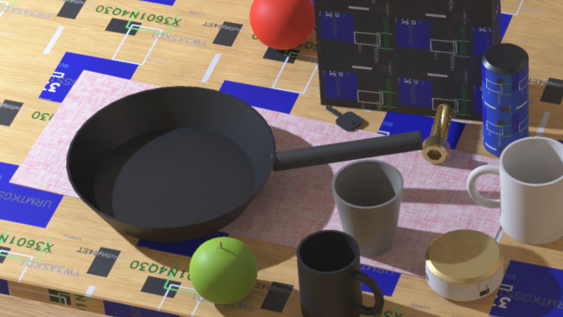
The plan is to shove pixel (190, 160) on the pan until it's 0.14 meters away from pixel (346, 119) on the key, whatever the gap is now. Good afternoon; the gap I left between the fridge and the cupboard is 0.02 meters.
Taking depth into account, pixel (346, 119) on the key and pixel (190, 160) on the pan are 0.19 meters apart.
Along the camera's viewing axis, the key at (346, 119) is 3.24 meters out.
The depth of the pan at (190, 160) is 3.2 meters.
